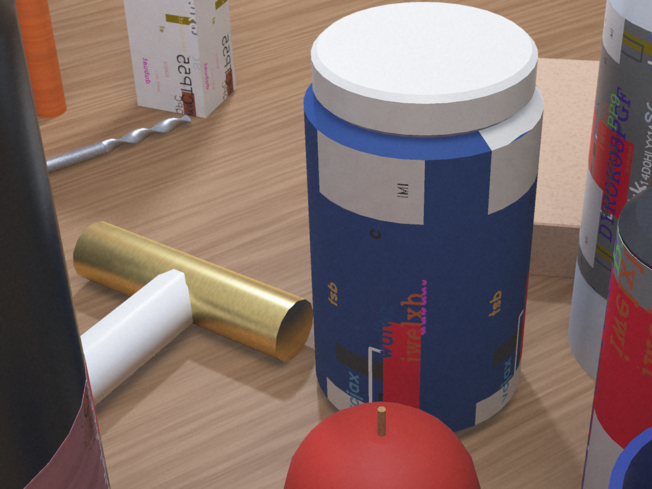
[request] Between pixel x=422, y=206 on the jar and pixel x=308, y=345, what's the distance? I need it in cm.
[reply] approximately 12.9 cm
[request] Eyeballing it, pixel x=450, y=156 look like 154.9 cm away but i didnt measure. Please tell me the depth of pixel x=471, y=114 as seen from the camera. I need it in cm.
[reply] approximately 35.4 cm
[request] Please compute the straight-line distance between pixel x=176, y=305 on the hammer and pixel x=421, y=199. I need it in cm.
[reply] approximately 14.4 cm
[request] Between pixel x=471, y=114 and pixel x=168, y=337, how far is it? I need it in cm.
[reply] approximately 17.5 cm
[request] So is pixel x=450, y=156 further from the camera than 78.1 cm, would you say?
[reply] nope
